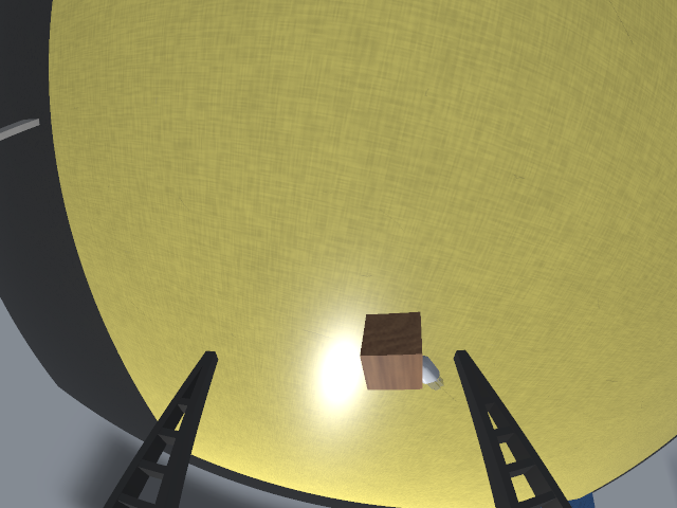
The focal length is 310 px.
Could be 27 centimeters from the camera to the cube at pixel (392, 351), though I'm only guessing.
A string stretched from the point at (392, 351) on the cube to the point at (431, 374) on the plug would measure 7 centimeters.
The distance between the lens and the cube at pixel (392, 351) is 19 centimeters.
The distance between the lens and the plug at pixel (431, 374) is 24 centimeters.
